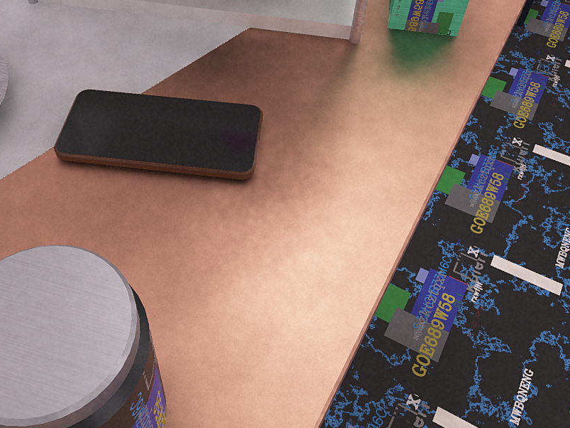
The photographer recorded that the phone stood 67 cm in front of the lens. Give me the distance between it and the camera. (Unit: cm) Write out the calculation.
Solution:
Distance from the camera ≈ 67.0 cm, as given
No estimate is needed, so the answer is 67.0 cm.
